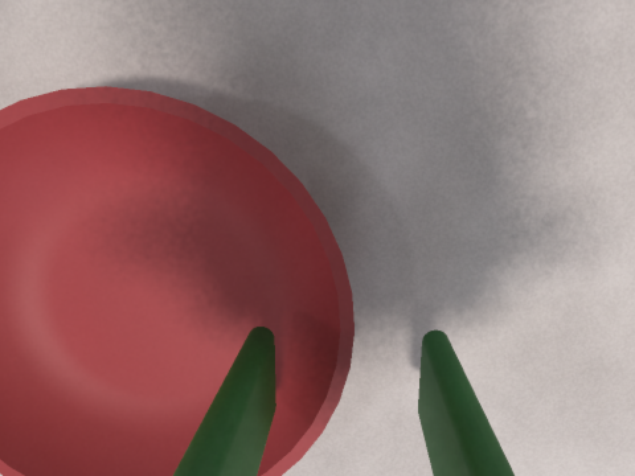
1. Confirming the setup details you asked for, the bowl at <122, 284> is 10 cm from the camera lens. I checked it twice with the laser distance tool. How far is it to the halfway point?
5 cm
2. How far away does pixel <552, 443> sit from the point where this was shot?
approx. 10.5 cm
